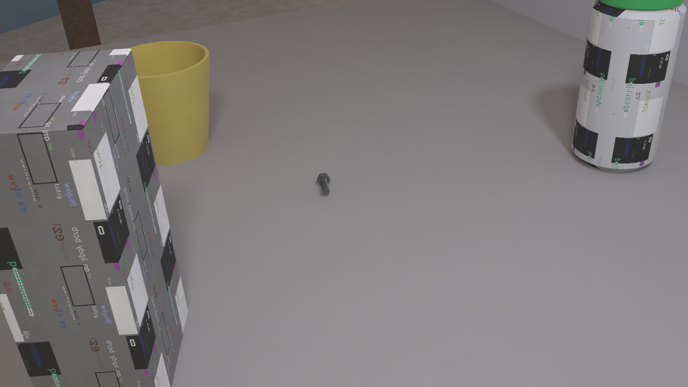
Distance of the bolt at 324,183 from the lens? 22.2 inches.
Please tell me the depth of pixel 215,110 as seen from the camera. 28.1 inches.
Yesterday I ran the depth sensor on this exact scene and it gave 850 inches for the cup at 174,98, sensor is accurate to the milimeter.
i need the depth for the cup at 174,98 Roughly 22.8 inches. The 850 inches figure must have the wrong number or unit.
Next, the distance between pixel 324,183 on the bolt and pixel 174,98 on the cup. 5.7 inches.
